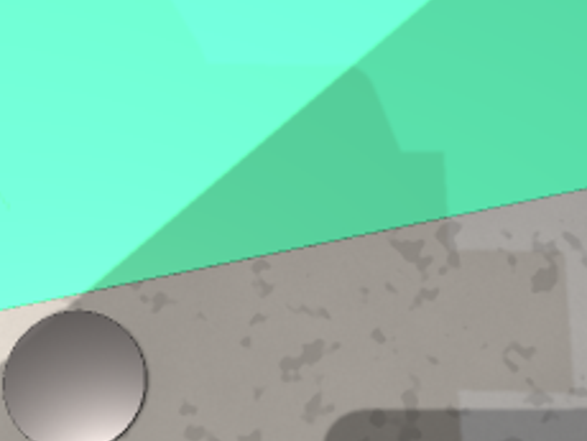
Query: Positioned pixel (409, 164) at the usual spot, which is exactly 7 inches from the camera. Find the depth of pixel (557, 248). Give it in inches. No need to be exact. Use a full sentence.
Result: Pixel (557, 248) has a depth from the camera of 7 inches.
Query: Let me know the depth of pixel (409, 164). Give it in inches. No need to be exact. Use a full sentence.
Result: The range from the camera to pixel (409, 164) is 7 inches.
